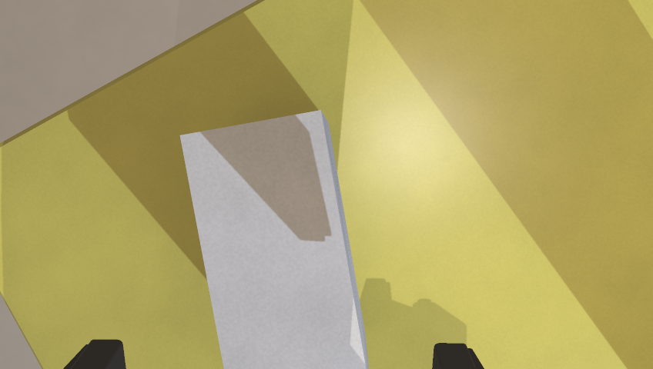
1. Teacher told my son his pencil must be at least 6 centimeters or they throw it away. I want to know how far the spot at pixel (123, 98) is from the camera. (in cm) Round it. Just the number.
19
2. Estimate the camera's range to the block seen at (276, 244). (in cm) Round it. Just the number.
14
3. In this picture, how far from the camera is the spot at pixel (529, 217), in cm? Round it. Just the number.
19
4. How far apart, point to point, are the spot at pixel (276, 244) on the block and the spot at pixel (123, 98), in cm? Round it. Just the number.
9
